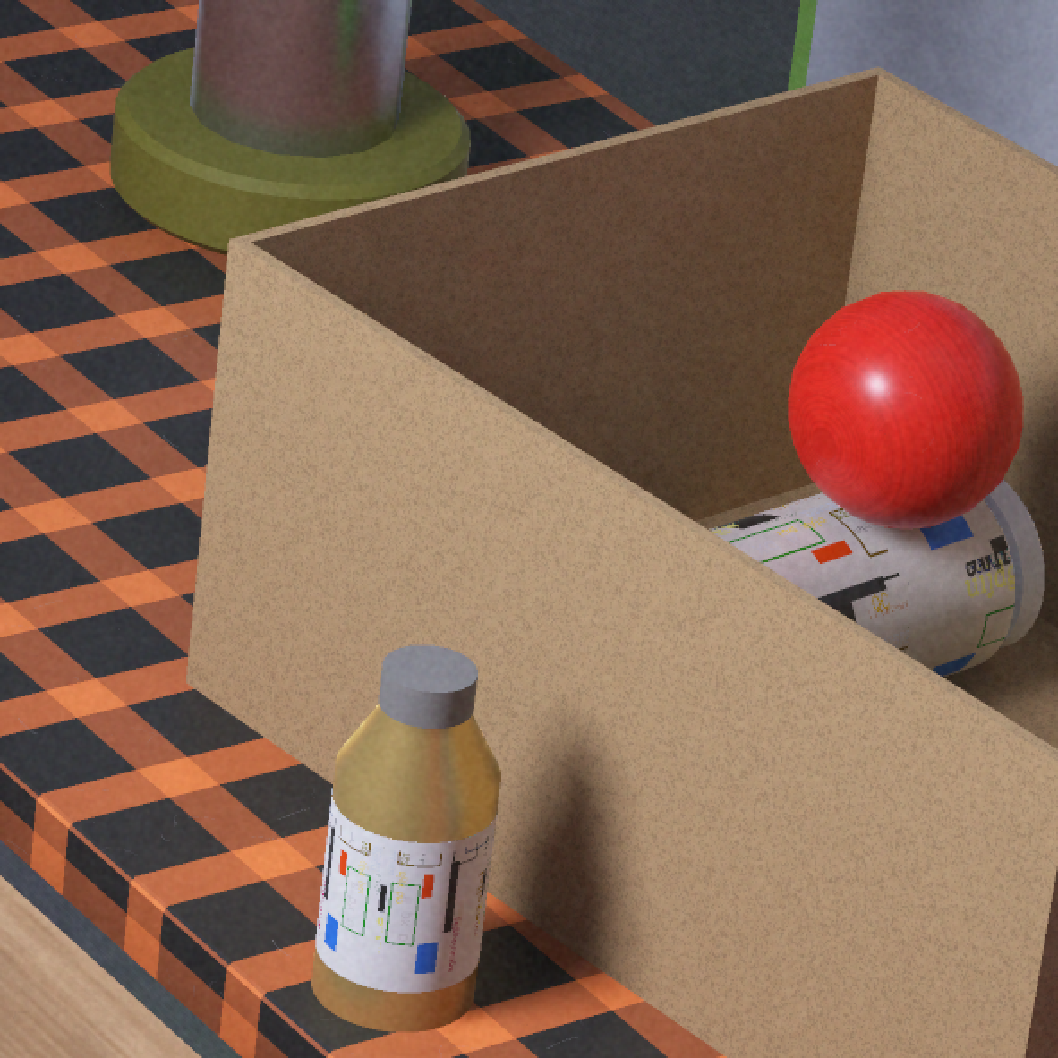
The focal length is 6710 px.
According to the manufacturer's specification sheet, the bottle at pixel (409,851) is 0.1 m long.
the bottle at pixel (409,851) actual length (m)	0.1
